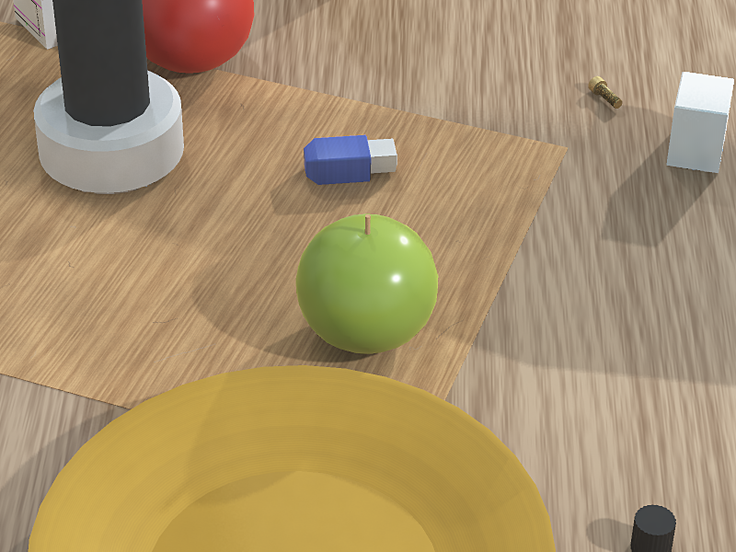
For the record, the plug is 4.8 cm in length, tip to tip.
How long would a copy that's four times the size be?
19.2 cm

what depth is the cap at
79.7 cm

